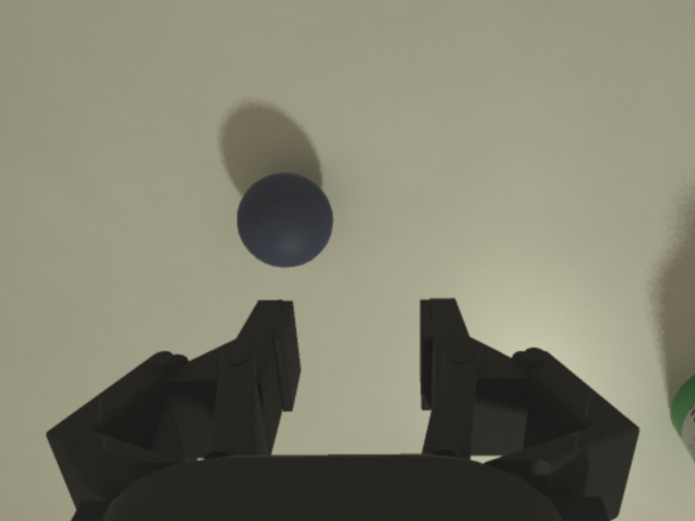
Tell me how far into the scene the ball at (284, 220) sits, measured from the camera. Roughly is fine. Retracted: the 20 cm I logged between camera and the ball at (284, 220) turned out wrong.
About 24 cm
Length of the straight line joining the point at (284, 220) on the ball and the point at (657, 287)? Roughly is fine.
About 18 cm
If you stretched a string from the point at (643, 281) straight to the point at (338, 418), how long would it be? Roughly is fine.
About 17 cm
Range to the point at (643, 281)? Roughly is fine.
About 28 cm
